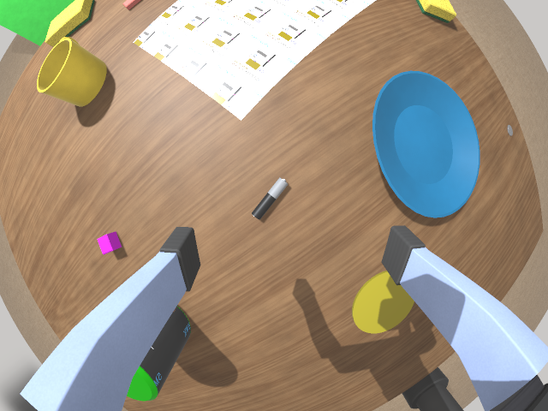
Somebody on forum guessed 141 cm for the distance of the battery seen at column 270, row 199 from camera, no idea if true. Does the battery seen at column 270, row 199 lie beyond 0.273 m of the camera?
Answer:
No.
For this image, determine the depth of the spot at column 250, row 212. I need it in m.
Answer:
0.217 m.
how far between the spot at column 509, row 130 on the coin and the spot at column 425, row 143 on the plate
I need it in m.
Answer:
0.233 m.
